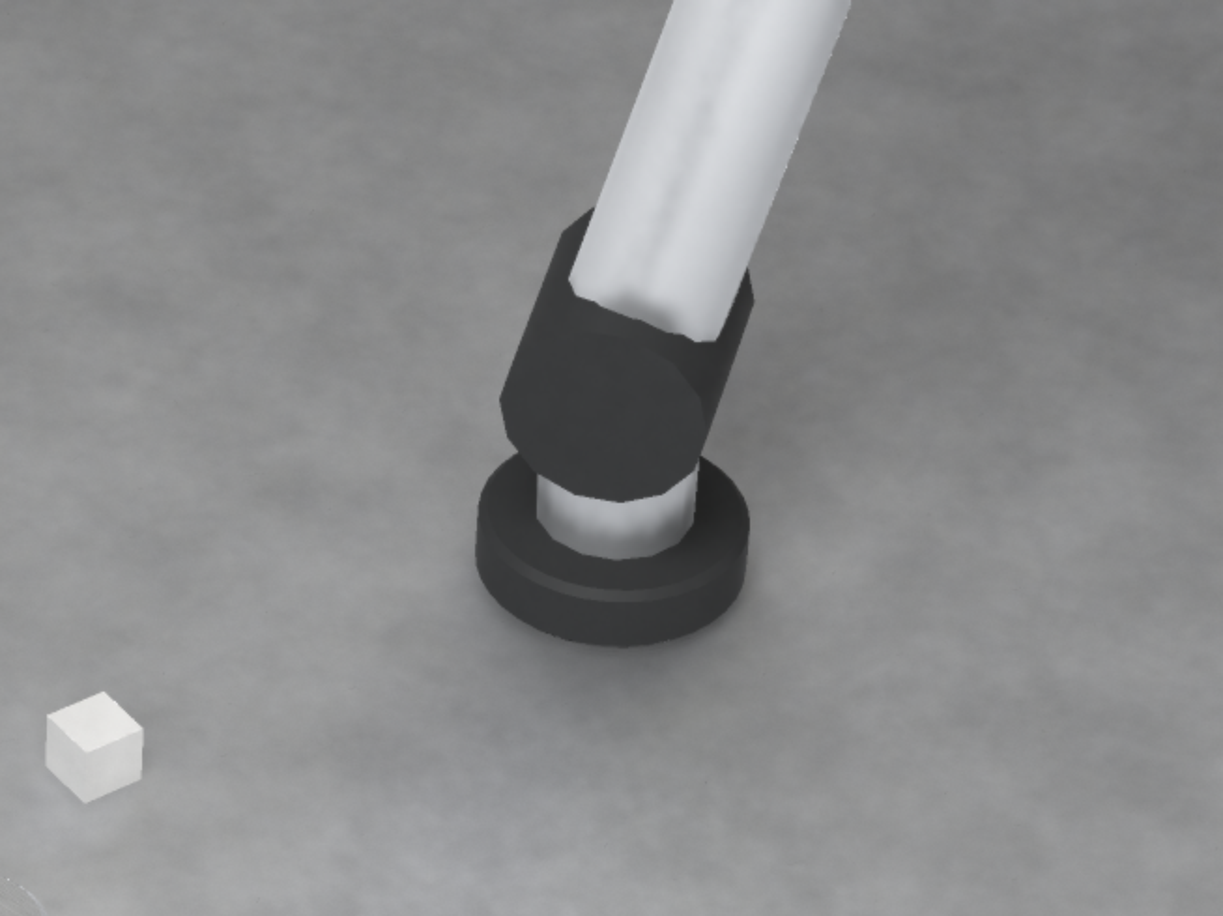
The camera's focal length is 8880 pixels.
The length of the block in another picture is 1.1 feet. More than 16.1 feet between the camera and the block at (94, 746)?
no
